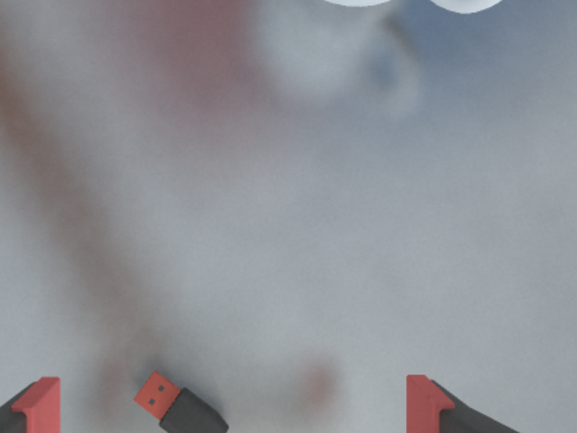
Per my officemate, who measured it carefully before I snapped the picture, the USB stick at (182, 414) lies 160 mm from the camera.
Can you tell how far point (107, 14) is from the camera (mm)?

191 mm

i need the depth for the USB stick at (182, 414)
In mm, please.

160 mm

